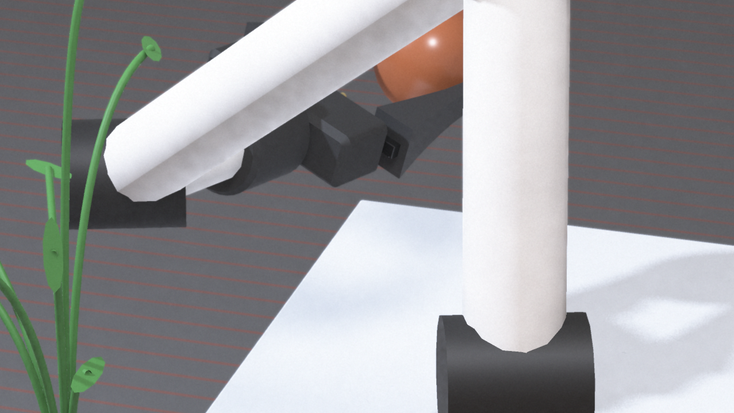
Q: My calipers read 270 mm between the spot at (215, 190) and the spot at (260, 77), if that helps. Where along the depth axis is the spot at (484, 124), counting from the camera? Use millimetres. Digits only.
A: 1442
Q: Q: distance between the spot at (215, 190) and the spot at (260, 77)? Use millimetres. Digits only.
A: 270
